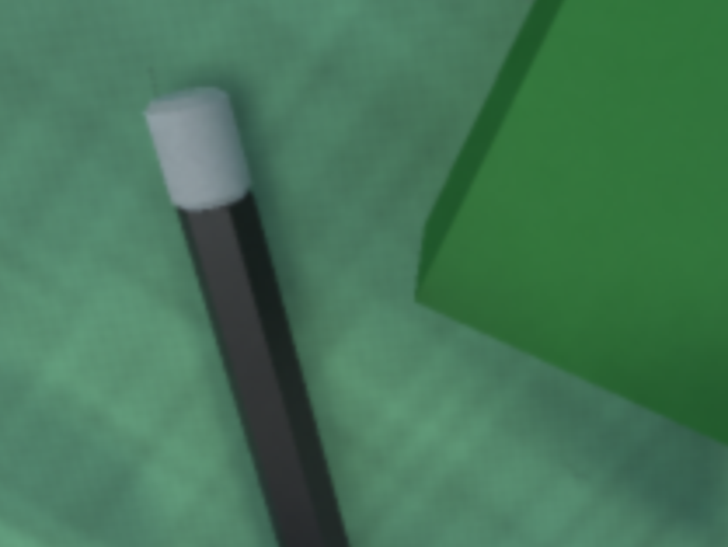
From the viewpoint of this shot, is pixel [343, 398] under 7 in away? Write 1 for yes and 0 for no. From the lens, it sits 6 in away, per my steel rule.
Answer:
1
